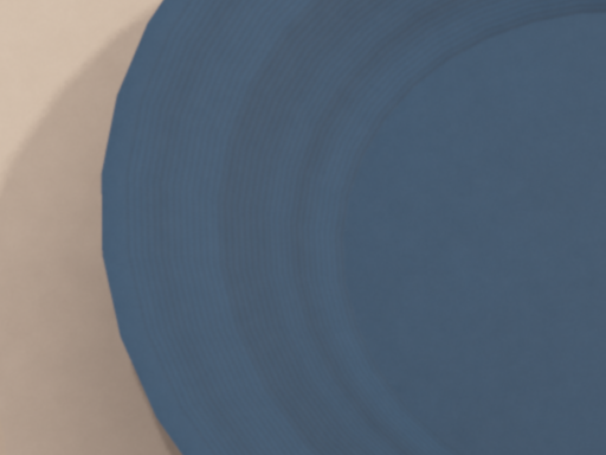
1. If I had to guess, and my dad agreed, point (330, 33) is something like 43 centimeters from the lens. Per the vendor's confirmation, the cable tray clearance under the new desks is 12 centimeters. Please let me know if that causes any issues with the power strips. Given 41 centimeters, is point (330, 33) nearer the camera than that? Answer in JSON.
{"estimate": true}
